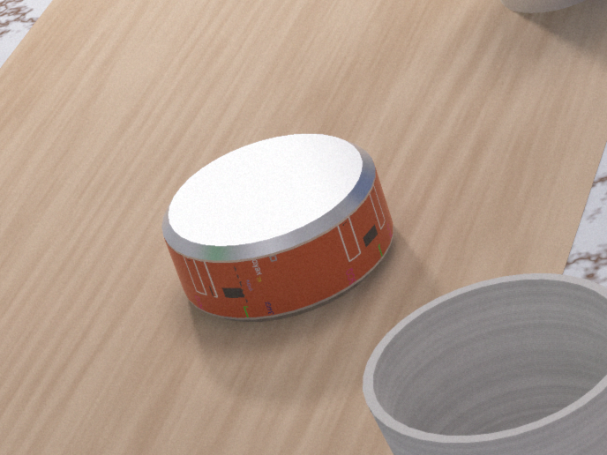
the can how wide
About 8.3 centimetres.
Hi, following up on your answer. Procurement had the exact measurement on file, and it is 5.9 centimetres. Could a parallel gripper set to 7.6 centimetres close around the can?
Yes.
